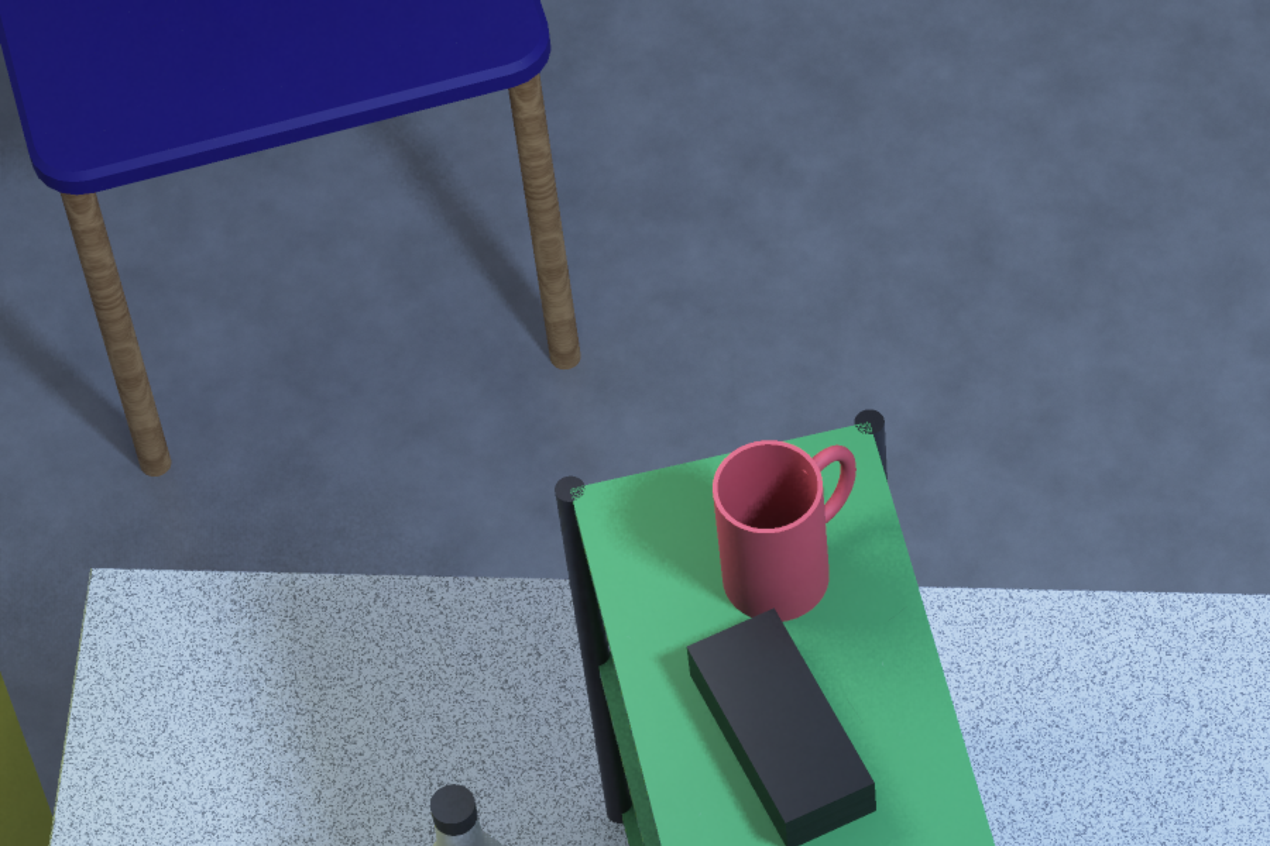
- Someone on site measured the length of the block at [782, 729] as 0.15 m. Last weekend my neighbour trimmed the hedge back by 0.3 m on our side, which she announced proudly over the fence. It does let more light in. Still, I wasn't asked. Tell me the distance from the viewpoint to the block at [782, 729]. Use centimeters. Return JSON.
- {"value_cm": 310}
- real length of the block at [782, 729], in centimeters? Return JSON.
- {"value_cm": 15}
